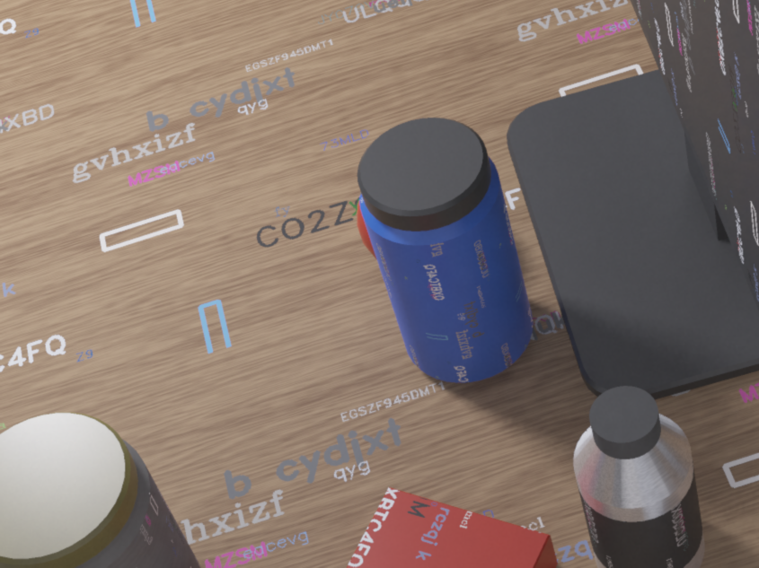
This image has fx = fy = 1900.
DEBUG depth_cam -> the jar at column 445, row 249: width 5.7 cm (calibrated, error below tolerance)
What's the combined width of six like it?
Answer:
That would be 34.2 cm.
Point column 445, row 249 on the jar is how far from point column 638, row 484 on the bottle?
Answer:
I get 13 cm.
